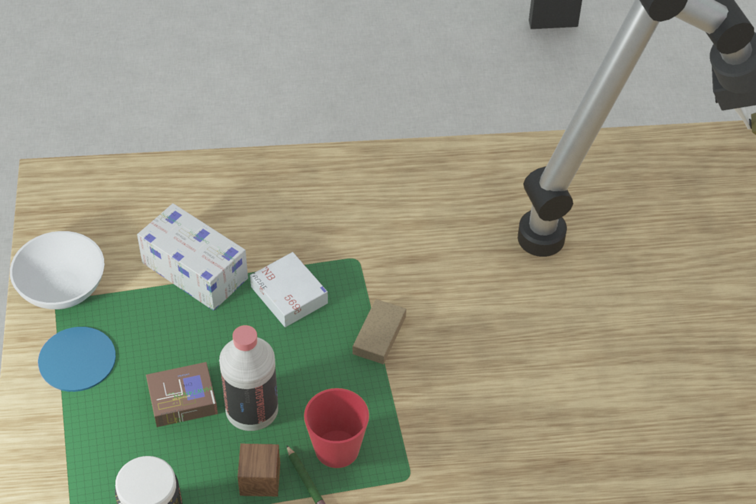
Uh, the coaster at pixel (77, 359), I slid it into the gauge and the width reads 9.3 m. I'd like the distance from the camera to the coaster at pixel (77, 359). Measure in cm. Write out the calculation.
9.3 m can't be right, so I'll go by the picture.
True span ≈ 10.4 cm
Endpoints: (39, 370), (114, 348)
Span in the image = √((114 − 39)² + (370 − 348)²) = 78 px
Focal length ≈ 1490 px
Distance from the camera = focal length × true span ÷ span in the image = 1490 × 10.4 ÷ 78 = 198.7 cm
